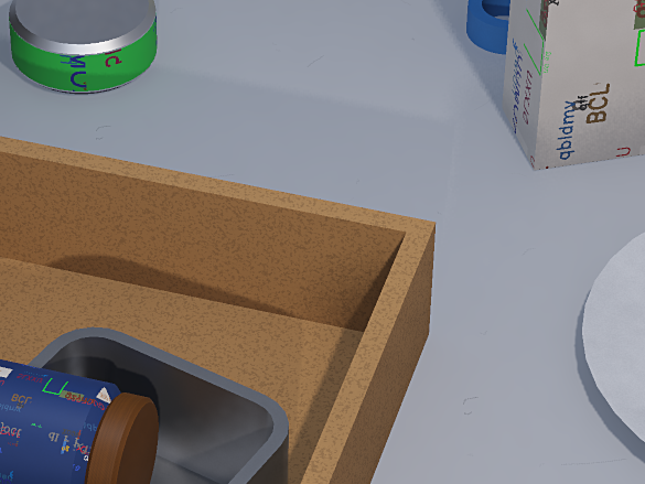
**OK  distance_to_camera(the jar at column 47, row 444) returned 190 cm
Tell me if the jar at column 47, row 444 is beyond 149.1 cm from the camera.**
Yes

